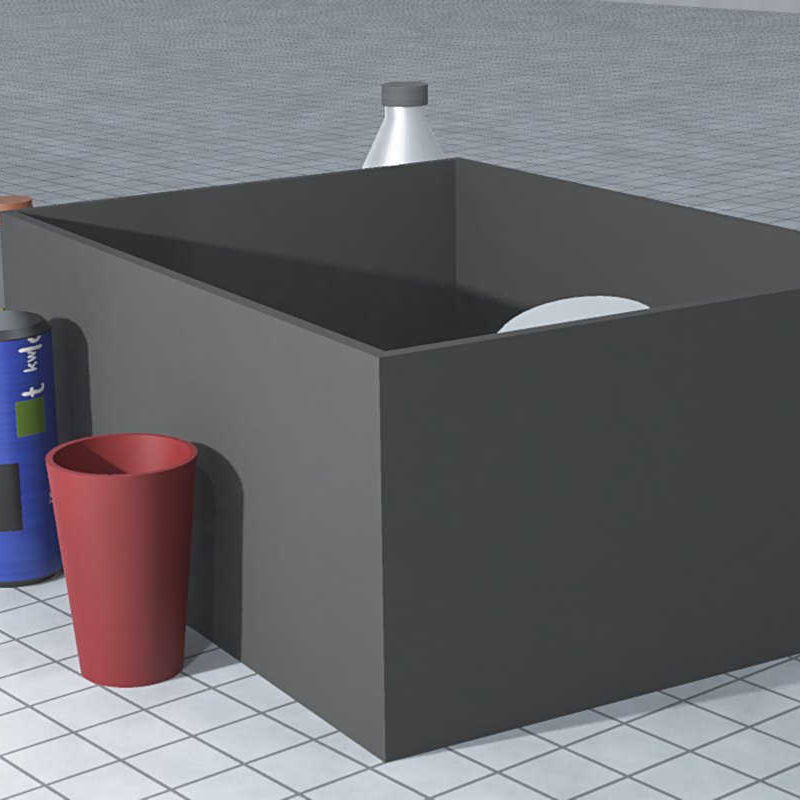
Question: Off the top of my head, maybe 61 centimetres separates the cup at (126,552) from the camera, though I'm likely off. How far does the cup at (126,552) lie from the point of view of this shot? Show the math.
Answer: Actual size ≈ 11.6 cm
Edge pixels: (121, 433), (121, 687)
Apparent size = 687 - 433 = 254 px
Focal length ≈ 2110 px
Depth = focal length * actual size / apparent size = 2110 * 11.6 / 254 = 96.4 cm
